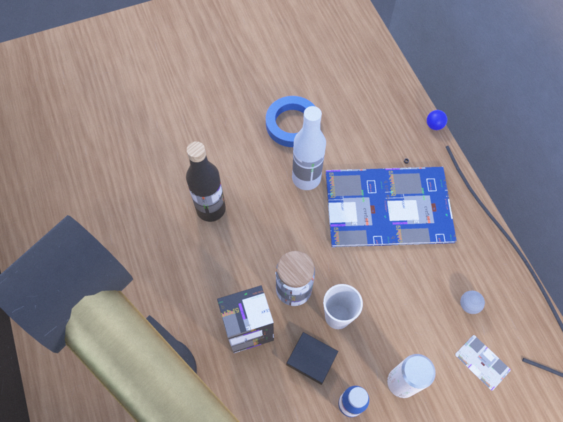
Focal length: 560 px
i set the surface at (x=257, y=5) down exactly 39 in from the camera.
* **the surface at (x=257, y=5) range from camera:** 39 in
